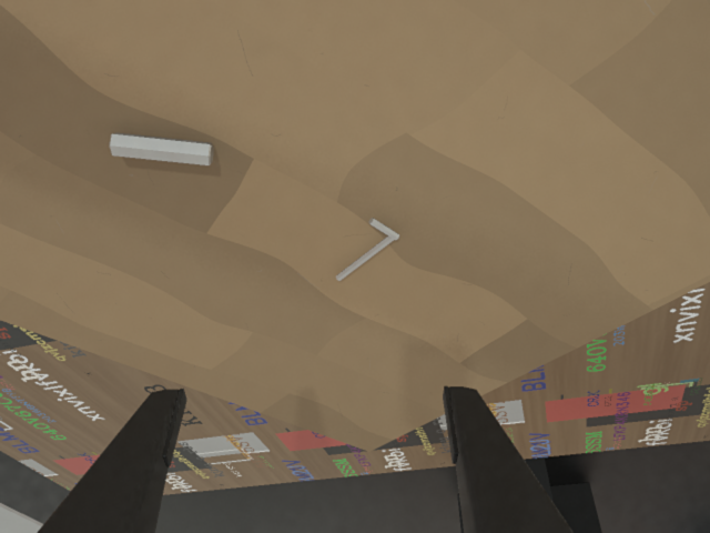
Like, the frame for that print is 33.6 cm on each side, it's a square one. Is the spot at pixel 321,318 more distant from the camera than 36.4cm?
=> No.
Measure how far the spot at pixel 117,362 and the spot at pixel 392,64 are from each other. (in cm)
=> 24.7cm.
